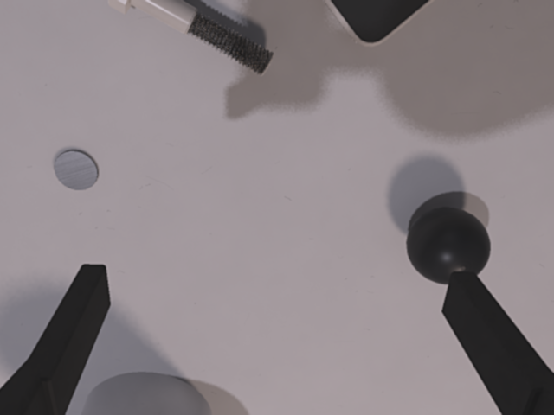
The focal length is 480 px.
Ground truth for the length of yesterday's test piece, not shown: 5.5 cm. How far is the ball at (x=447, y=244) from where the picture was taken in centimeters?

23.3 cm

